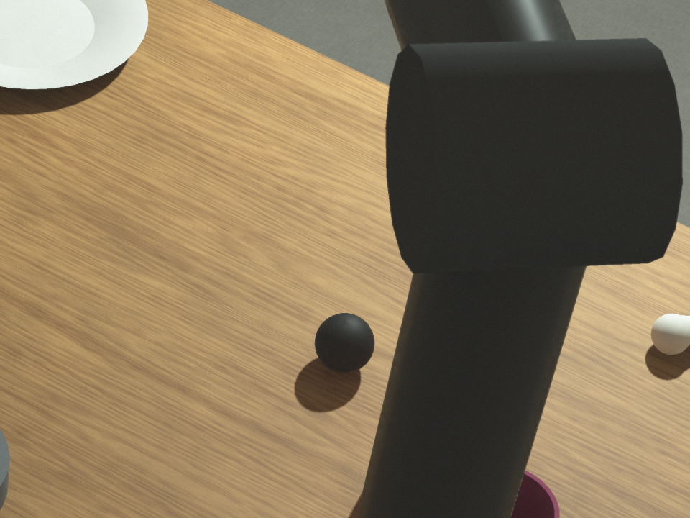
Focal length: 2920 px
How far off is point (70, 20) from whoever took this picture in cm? About 217.3 cm.
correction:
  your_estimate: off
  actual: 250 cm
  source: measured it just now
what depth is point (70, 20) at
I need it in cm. 250 cm.
